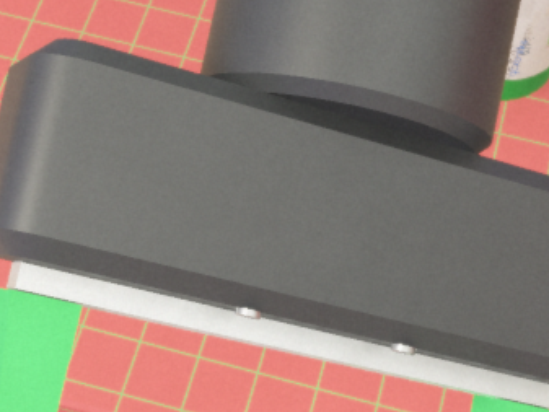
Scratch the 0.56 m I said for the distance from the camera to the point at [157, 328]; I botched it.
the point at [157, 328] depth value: 0.55 m.
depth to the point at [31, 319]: 0.26 m.
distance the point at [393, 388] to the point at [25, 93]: 0.32 m.
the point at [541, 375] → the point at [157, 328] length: 0.28 m.
